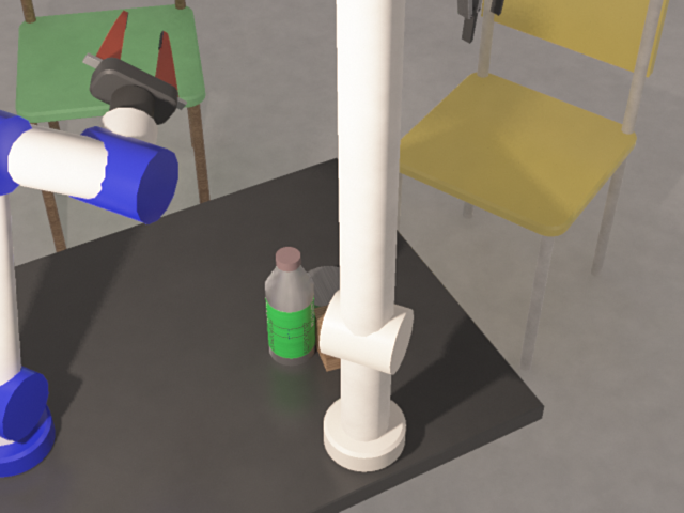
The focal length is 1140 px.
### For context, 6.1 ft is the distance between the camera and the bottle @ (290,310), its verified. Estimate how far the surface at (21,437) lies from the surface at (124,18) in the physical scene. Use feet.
2.2 ft

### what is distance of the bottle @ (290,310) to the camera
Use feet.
The depth is 6.1 ft.

